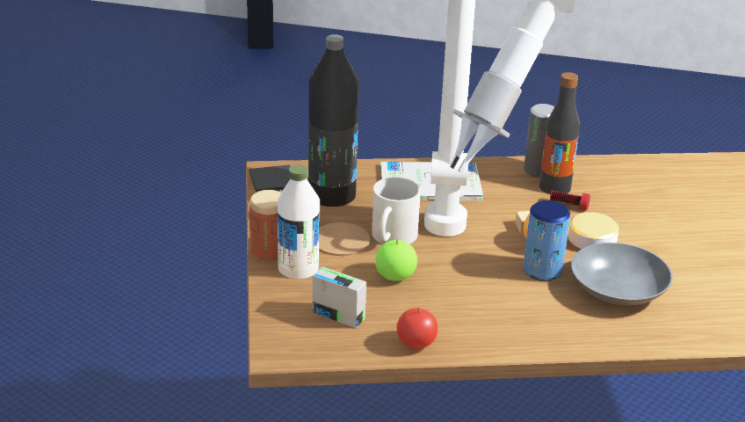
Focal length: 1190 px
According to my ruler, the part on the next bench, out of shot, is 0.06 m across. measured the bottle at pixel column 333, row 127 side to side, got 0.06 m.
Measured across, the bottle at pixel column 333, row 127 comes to 0.06 m.
